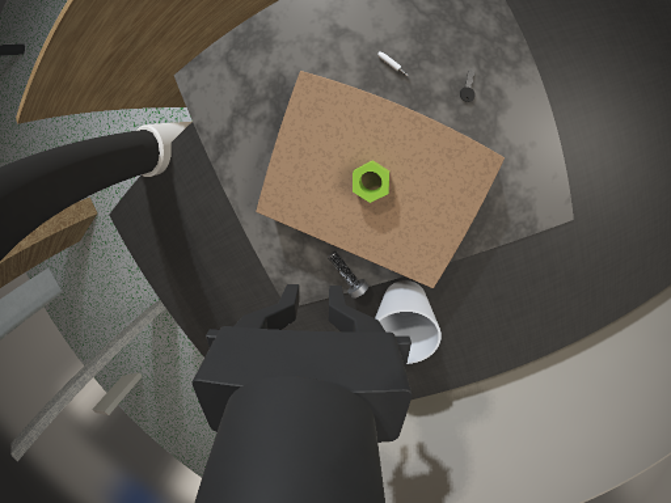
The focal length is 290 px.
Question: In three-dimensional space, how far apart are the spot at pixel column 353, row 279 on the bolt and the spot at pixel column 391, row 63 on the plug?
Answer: 29 cm

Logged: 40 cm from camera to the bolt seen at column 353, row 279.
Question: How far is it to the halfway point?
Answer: 20 cm

